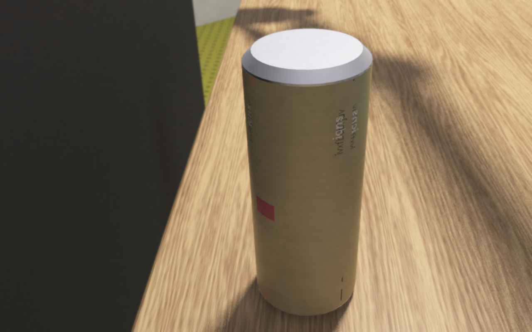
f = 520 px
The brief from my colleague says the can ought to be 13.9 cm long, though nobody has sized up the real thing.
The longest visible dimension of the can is 13.8 cm.
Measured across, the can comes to 5 cm.
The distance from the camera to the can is 20.7 cm.
